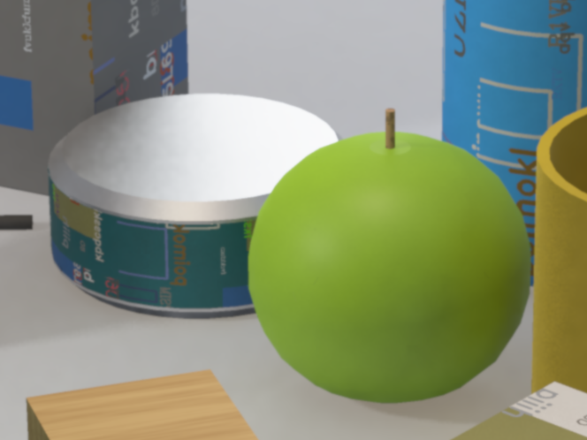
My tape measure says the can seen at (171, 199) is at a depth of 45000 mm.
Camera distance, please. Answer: About 913 mm, going by the photo. Is 45000 mm a typo?
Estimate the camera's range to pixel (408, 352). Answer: 846 mm
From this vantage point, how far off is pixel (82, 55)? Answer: 977 mm
